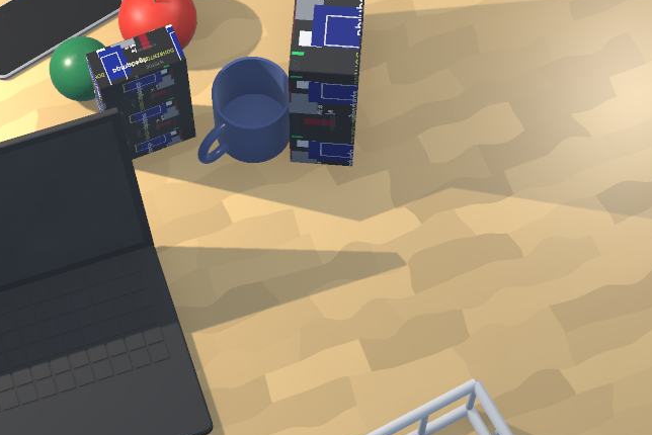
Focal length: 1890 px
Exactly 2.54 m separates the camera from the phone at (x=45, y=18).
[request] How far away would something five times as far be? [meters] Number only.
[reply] 12.7
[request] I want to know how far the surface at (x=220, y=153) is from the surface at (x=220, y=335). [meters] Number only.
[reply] 0.24
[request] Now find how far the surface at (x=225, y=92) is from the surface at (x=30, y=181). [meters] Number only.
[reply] 0.32
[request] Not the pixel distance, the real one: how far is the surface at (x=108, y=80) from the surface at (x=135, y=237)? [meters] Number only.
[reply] 0.23
